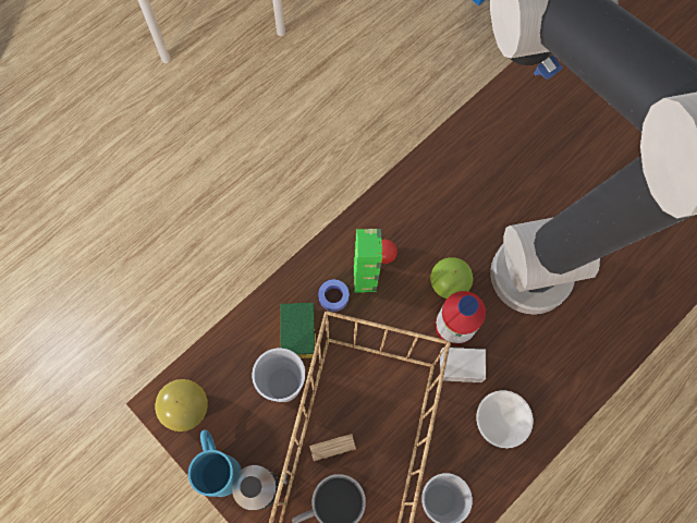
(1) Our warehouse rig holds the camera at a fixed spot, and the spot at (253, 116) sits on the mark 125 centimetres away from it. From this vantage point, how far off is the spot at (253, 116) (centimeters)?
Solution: 125
